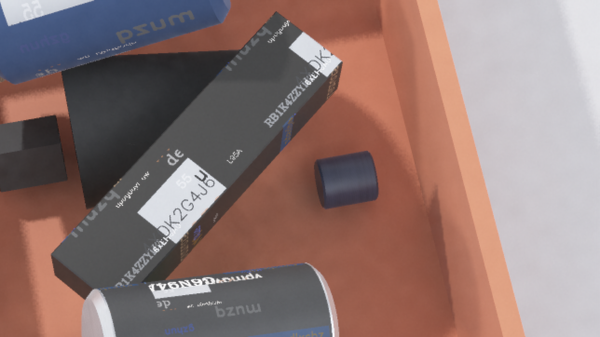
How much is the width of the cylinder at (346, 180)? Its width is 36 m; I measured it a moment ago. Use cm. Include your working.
36 m can't be right, so I'll go by the picture.
Depth ≈ 108.4 cm
Endpoints: (316, 185), (376, 174)
Size in the image = √((376 - 316)² + (185 - 174)²) = 61 px
Focal length ≈ 1840 px
Actual size = depth · size in the image / focal length = 108.4 · 61 / 1840 = 3.6 cm
